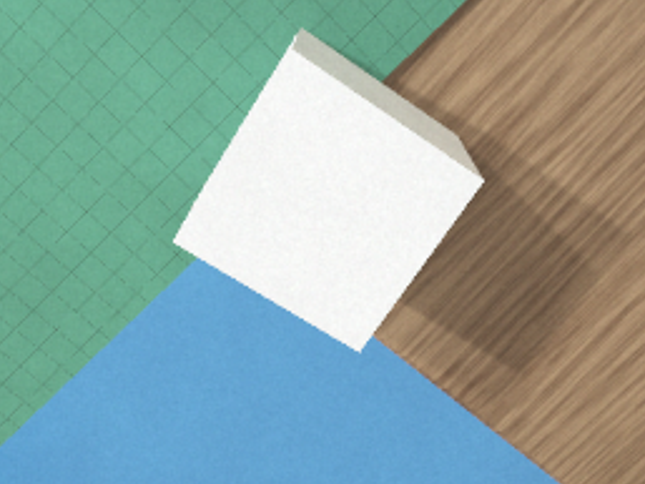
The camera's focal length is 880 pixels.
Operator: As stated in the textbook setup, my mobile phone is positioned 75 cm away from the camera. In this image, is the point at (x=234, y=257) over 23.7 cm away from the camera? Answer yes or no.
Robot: No
